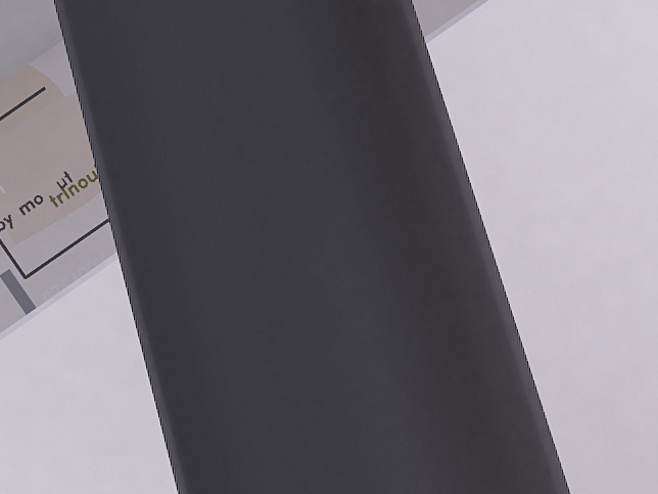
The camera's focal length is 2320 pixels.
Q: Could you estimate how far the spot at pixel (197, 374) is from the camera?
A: Roughly 44.1 cm
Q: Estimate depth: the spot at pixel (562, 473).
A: Roughly 45.2 cm
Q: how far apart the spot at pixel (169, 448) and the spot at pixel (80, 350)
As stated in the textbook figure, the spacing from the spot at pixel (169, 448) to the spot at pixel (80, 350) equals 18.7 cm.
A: 18.7 cm
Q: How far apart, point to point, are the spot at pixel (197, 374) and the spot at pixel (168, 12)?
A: Roughly 7.2 cm
